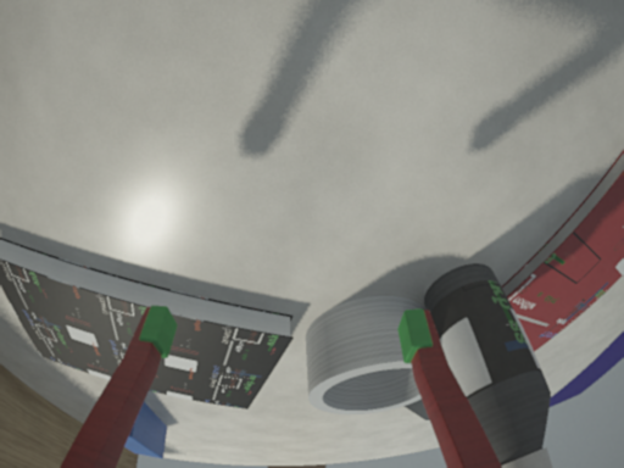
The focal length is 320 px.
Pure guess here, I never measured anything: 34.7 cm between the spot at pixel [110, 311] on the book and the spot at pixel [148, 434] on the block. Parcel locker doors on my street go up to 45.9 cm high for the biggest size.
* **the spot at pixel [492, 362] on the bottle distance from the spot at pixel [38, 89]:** 25.9 cm.
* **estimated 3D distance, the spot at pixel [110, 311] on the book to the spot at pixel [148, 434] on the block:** 27 cm.
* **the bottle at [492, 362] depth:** 13.7 cm.
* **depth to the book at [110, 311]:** 17.4 cm.
